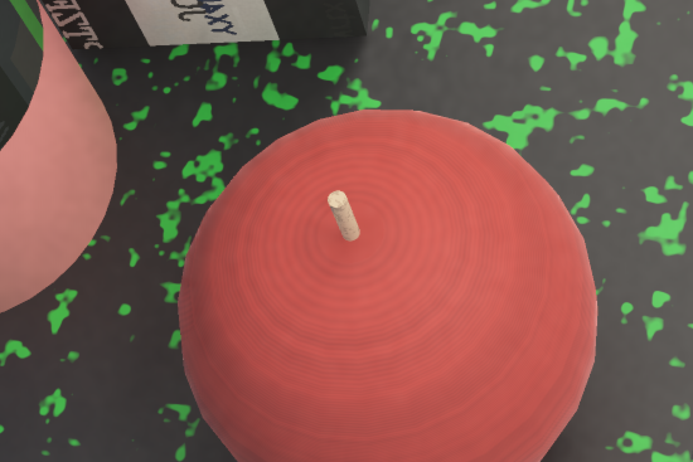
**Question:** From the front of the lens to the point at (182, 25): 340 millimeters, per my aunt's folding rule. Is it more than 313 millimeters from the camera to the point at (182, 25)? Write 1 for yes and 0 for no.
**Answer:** 1

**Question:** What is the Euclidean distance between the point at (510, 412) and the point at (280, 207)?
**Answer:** 48 millimeters.

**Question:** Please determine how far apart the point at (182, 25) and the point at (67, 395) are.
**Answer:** 83 millimeters.

